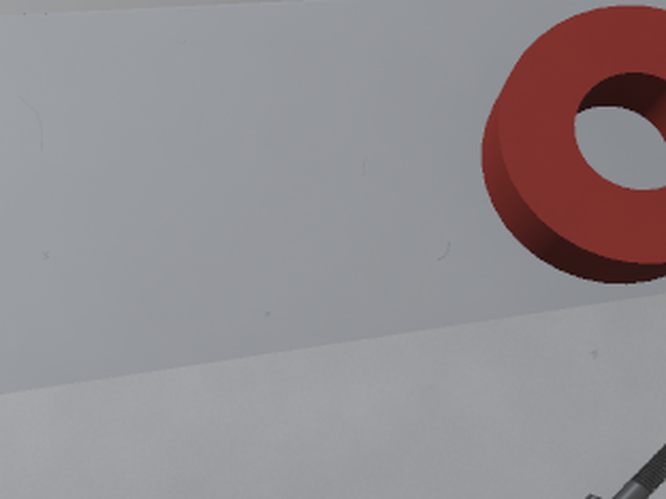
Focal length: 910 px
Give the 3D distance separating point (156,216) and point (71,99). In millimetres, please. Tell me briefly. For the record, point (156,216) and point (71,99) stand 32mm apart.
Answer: Straight line: 32mm.
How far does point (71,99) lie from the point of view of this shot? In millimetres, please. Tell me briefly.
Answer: 189mm.
